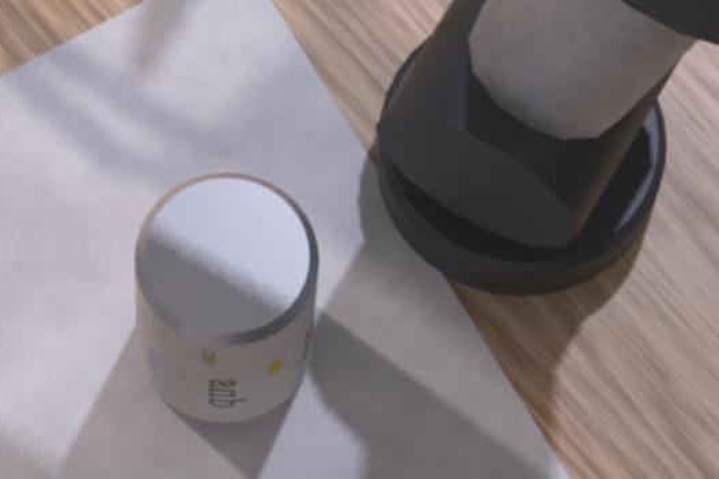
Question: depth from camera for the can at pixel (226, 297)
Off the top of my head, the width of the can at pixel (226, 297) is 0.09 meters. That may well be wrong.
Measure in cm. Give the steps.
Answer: Real span ~ 7.2 cm
Edges: (136, 298), (316, 298)
Span in pixels = 316 - 136 = 180 px
Focal length ~ 4220 px
Depth = focal length * real span / span in pixels = 4220 * 7.2 / 180 = 168.8 cm
